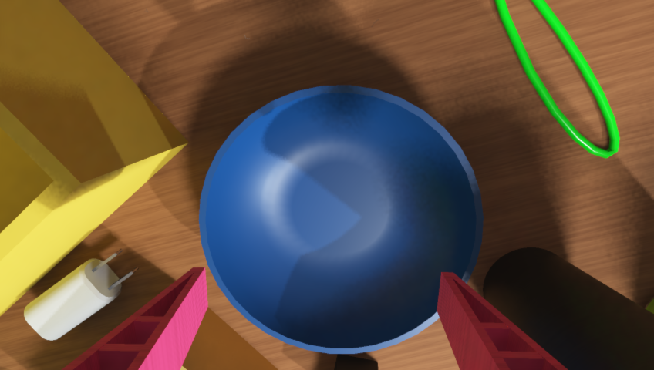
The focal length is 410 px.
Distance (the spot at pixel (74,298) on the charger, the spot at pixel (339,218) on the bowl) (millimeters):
143
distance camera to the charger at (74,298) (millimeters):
213
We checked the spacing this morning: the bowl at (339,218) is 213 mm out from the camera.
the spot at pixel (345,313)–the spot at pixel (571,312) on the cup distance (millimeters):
101
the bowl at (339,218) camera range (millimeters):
213
